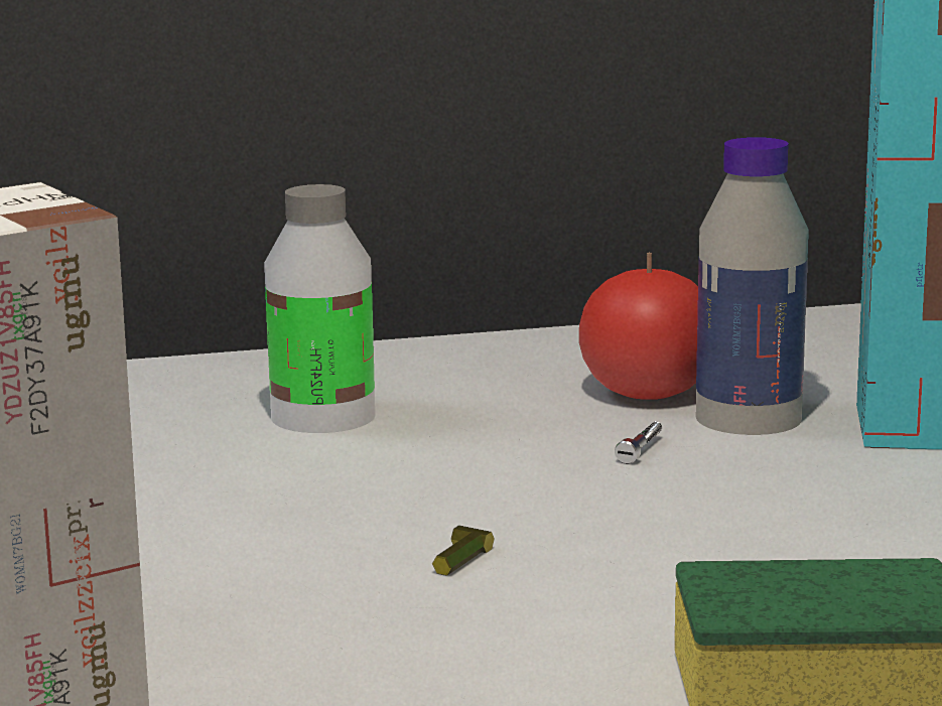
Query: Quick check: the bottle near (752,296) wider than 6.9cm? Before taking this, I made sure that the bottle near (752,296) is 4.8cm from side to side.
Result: no
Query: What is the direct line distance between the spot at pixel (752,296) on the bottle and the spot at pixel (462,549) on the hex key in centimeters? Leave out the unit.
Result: 21
